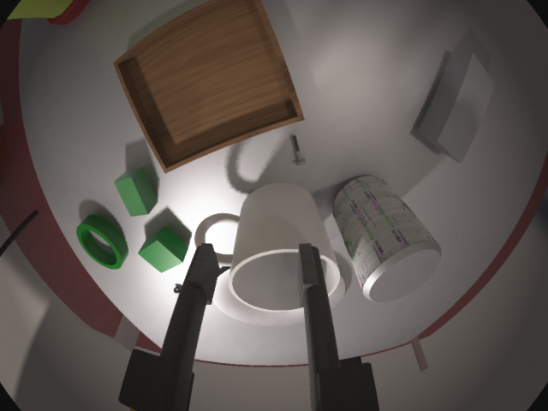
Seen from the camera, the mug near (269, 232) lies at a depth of 0.14 m.
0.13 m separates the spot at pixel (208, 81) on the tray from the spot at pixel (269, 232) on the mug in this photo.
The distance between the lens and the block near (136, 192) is 0.17 m.
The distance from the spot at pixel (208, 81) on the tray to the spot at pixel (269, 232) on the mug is 0.13 m.
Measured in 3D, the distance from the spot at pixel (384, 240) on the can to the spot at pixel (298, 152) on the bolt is 0.1 m.
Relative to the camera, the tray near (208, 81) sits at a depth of 0.14 m.
